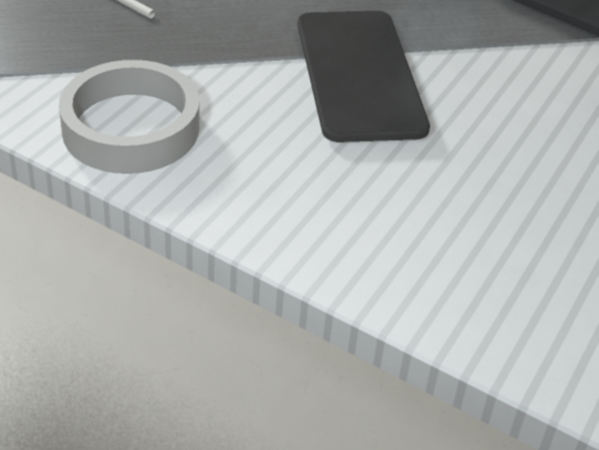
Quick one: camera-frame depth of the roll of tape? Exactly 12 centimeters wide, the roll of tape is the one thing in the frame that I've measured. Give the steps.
Real span ≈ 12.0 cm, as given
Edge pixels: (60, 116), (198, 116)
Span in pixels = 198 - 60 = 138 px
Focal length ≈ 1030 px
Distance from the camera = focal length * real span / span in pixels = 1030 * 12.0 / 138 = 89.6 cm
